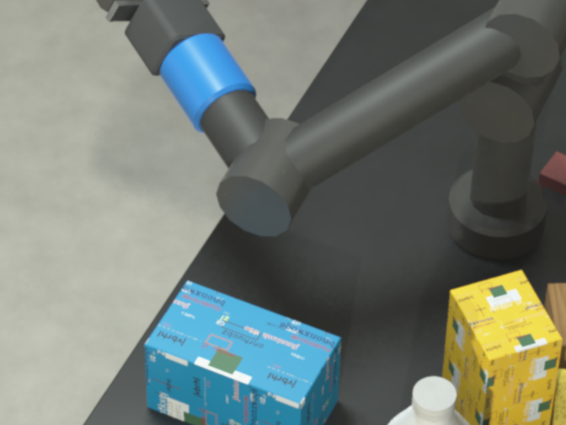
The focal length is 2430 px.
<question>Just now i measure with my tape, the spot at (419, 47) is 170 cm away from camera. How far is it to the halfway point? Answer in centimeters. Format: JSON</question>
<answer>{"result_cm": 85}</answer>
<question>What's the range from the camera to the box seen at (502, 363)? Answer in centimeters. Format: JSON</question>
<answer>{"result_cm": 139}</answer>
